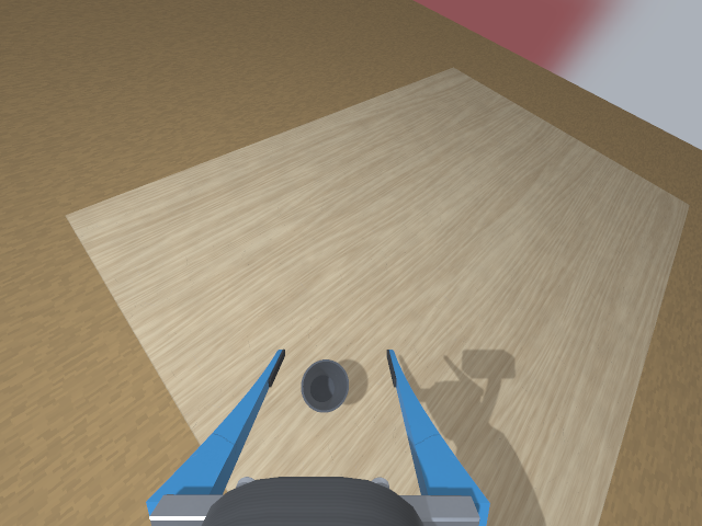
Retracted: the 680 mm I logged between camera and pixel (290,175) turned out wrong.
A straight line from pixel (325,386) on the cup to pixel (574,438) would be 488 mm long.
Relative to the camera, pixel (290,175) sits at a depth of 708 mm.
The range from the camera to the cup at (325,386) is 454 mm.
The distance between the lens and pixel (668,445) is 1115 mm.
